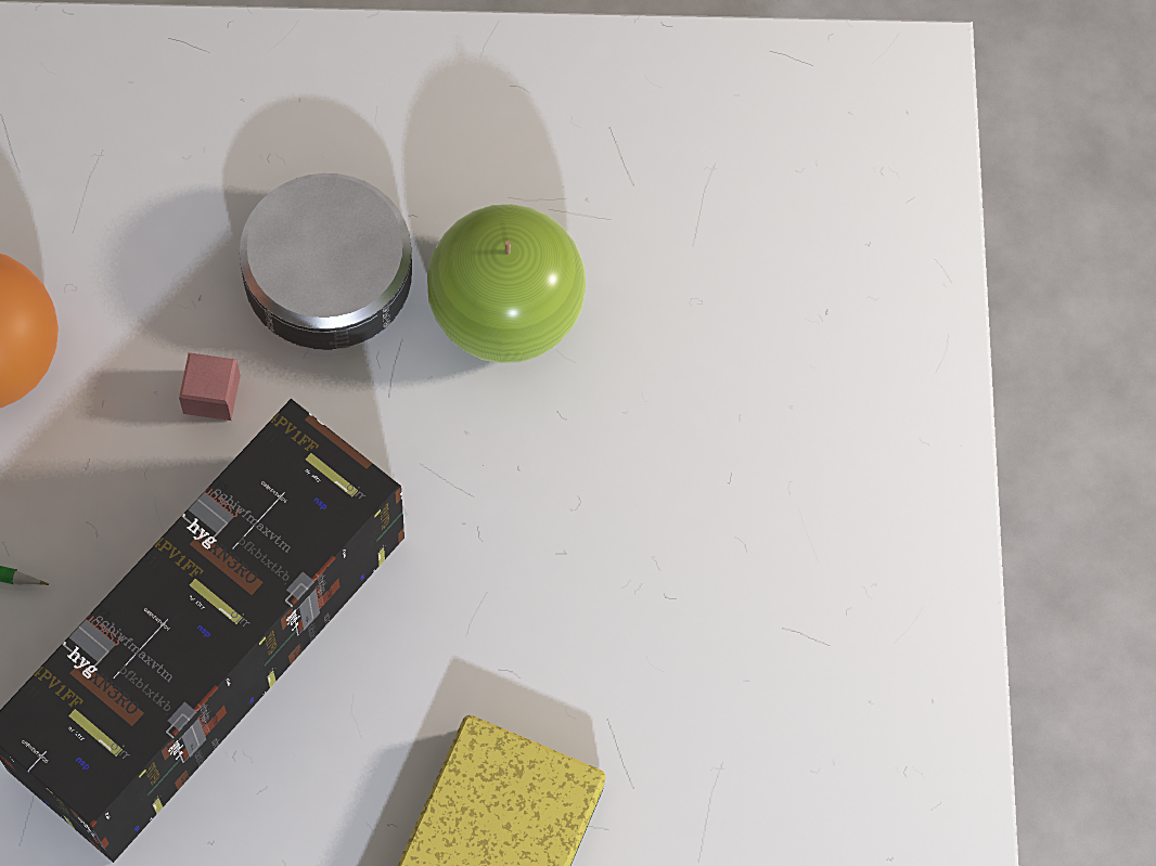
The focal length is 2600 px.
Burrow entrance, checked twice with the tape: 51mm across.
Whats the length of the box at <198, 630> 212mm
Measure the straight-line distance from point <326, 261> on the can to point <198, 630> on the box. 212mm
